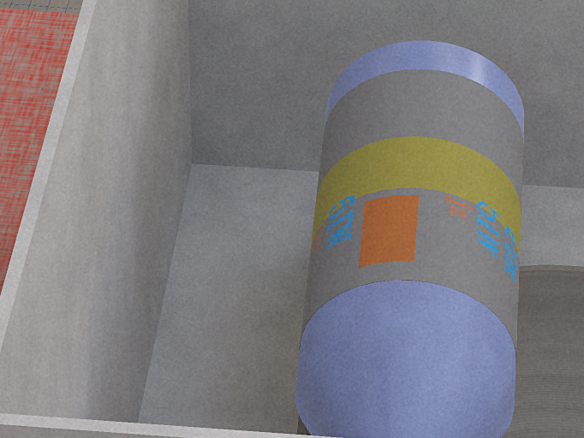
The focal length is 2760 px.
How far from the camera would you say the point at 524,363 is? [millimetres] 1017 mm
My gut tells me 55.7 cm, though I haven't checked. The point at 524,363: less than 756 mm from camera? No
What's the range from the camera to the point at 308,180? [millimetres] 1139 mm
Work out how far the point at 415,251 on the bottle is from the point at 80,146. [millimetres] 112 mm
